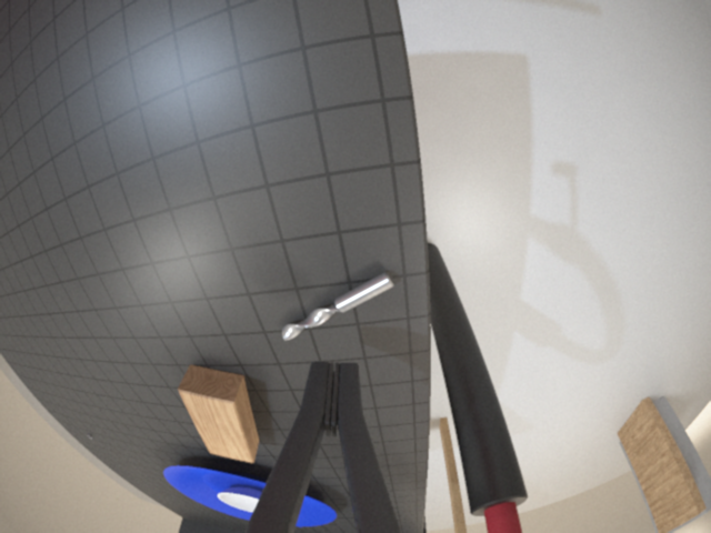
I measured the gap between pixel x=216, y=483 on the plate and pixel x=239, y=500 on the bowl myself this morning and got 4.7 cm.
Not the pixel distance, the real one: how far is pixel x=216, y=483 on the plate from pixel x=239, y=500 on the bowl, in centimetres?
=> 4.7 cm.
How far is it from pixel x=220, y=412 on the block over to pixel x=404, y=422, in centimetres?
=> 15.3 cm.
